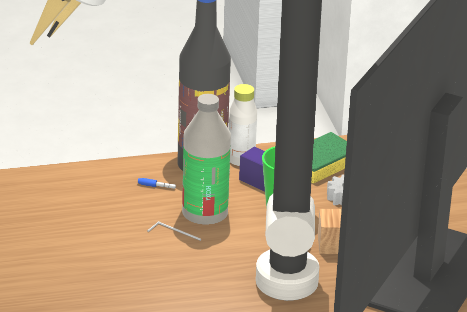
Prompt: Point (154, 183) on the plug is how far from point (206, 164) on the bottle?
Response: 0.15 m

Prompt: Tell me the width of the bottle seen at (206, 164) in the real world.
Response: 0.07 m

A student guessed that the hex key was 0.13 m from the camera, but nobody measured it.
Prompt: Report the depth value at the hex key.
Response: 2.6 m

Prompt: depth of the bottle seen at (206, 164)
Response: 2.56 m

